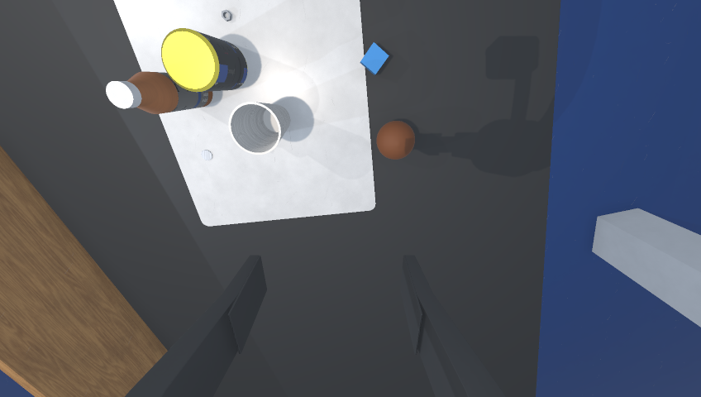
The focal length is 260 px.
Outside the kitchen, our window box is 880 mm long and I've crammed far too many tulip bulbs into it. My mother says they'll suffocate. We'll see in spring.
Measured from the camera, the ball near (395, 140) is 419 mm away.
